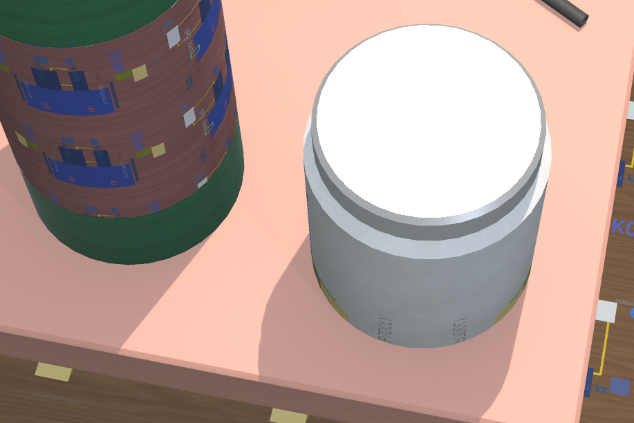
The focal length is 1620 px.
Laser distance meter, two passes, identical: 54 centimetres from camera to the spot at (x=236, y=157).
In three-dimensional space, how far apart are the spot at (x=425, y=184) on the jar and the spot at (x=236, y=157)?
I get 10.2 centimetres.
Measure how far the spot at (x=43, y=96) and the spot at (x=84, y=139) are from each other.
2.3 centimetres
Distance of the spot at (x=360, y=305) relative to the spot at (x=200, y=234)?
6.7 centimetres
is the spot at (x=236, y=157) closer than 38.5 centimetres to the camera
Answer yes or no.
no
